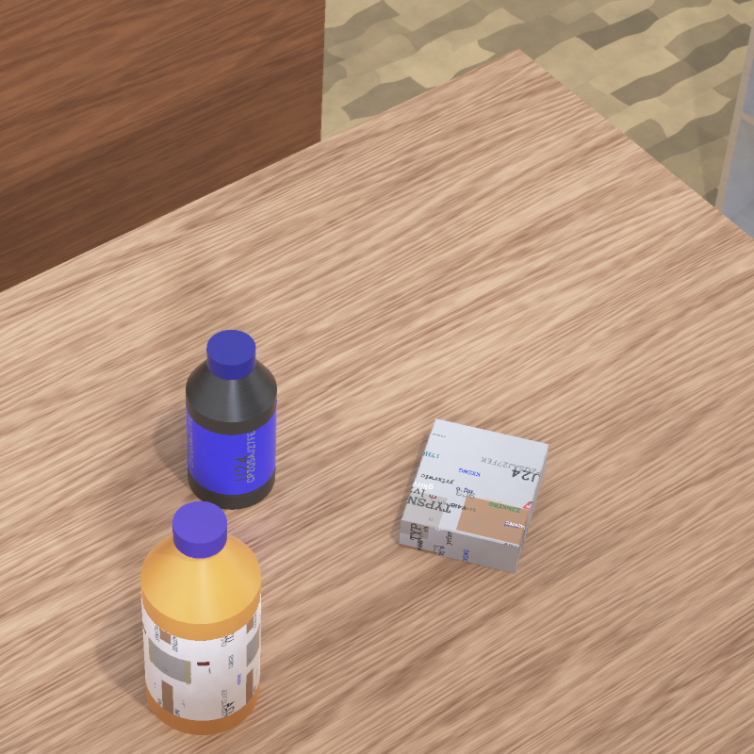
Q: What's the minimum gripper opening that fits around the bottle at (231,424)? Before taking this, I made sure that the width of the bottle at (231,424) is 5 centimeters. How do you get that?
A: True span = 5.0 cm, as given
There's nothing to calculate: the width is 5.0 cm.
